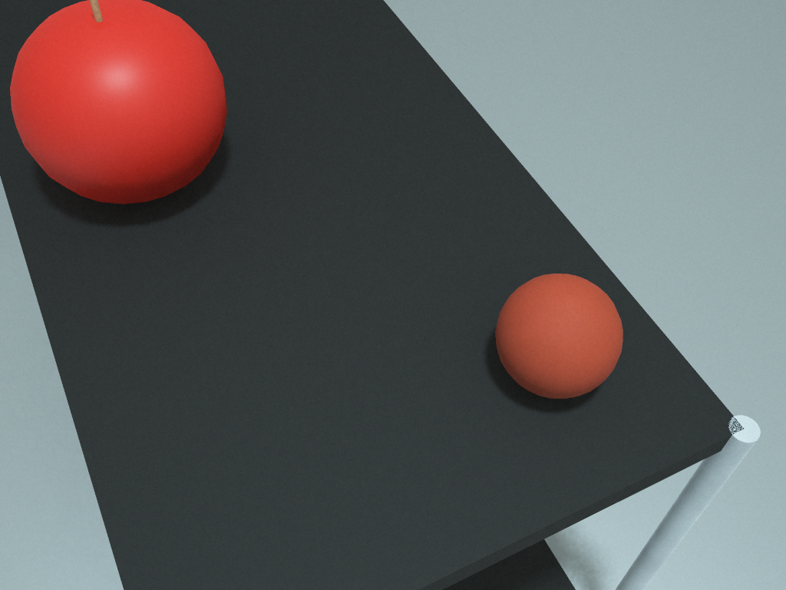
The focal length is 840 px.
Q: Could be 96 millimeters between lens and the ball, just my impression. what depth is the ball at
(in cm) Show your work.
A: Actual span ≈ 3.8 cm
Edges: (496, 336), (622, 336)
Apparent span = 622 - 496 = 126 px
Distance from the camera = focal length · actual span / apparent span = 840 · 3.8 / 126 = 25.3 cm
